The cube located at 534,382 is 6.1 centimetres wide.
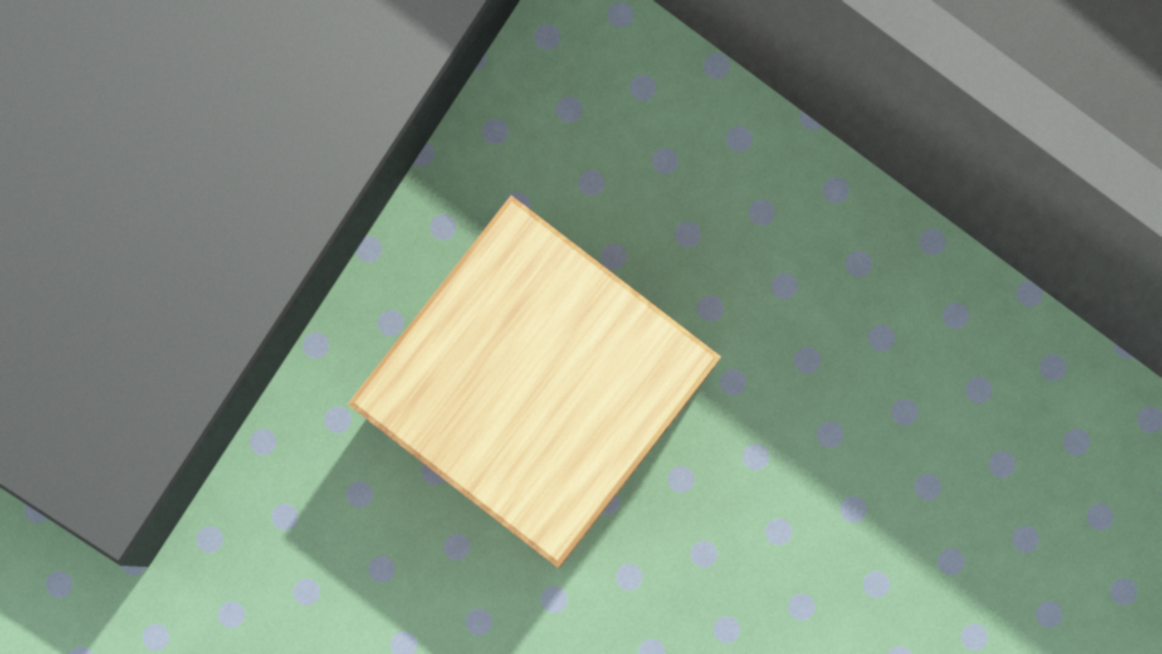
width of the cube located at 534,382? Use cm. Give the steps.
Physical size = 6.1 cm (your figure)
There's nothing to calculate: the width is 6.1 cm.
